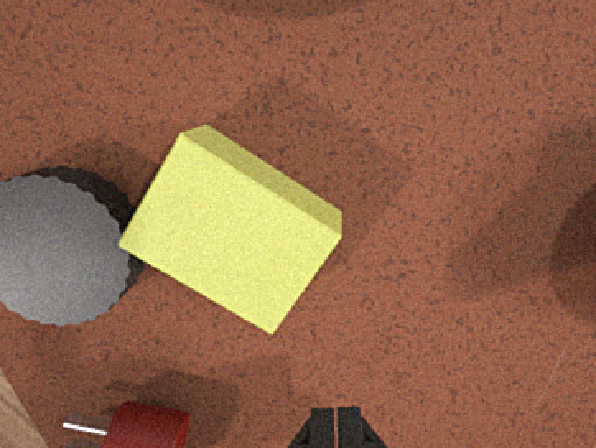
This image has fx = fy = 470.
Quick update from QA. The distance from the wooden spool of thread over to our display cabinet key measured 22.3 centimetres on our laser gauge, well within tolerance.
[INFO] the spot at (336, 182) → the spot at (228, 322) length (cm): 7
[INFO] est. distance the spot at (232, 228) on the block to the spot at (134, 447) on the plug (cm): 9.5
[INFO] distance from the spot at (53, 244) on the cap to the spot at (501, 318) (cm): 16.2
